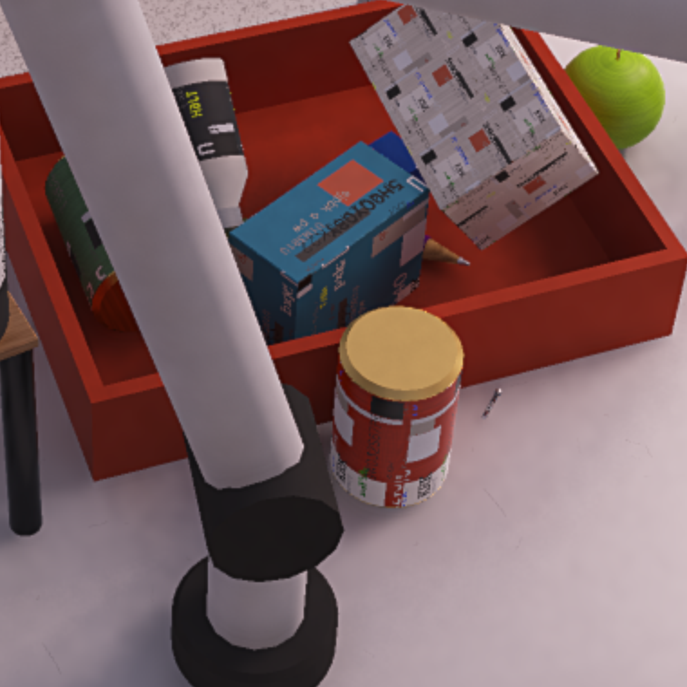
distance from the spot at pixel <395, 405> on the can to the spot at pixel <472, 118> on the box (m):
0.2
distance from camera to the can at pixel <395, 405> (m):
1.3
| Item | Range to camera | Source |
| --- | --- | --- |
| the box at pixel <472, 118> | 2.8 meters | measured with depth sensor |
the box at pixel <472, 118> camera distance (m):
2.8
